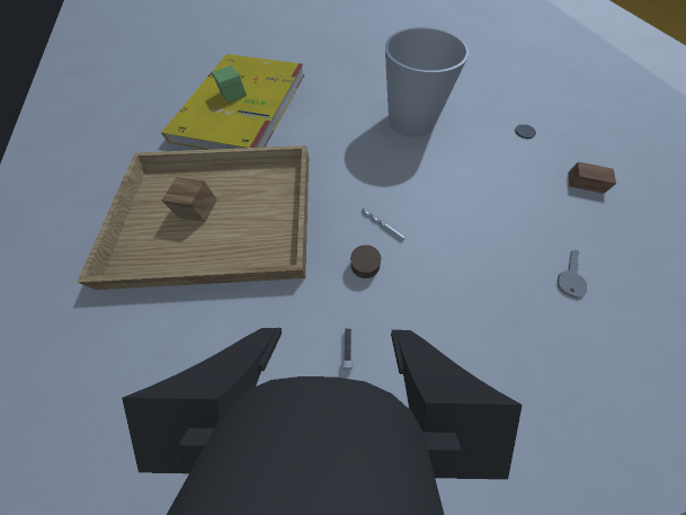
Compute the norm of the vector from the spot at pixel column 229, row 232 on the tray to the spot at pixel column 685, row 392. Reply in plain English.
41.9cm

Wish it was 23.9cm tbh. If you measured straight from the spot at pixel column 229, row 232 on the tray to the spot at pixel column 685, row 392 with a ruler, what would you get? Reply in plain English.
Roughly 41.9cm.

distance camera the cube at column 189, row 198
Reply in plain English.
27.8cm or so.

